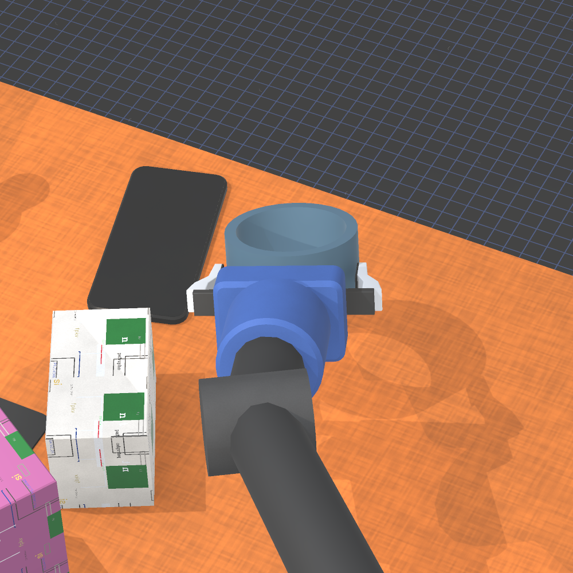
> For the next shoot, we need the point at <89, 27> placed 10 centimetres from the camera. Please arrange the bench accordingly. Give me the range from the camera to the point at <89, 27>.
Around 338 centimetres.
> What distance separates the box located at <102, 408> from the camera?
Around 153 centimetres.
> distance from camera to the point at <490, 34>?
It's roughly 335 centimetres from the lens.
